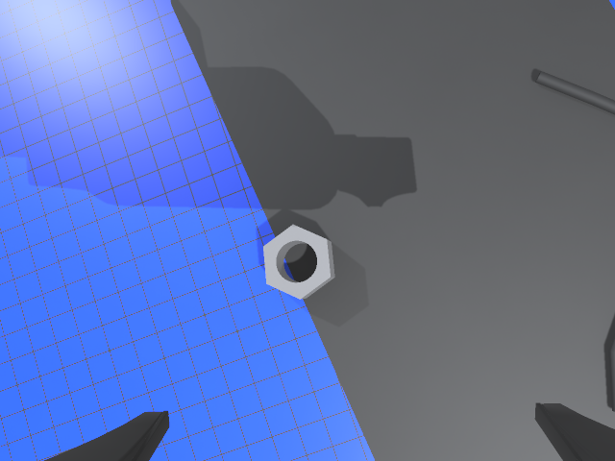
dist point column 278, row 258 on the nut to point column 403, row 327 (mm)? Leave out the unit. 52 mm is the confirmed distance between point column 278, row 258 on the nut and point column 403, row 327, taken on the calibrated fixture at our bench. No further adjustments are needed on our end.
52

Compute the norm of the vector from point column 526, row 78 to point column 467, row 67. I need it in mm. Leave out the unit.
22

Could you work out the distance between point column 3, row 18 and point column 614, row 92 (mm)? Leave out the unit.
251

